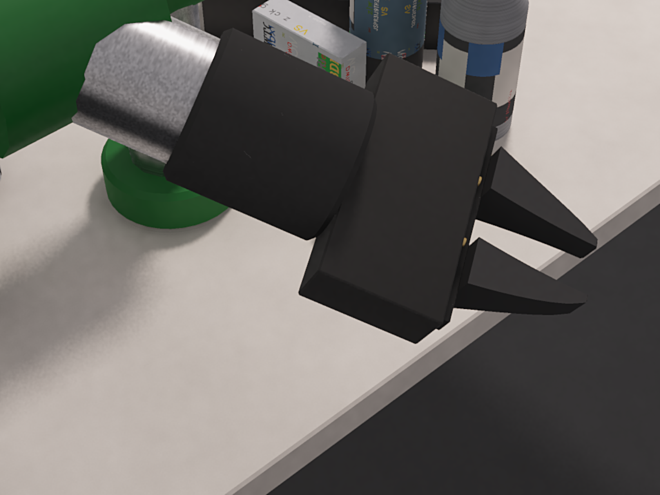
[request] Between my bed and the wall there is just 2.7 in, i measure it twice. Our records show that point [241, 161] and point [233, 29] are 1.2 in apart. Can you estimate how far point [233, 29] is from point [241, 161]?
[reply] Straight line: 1.2 in.
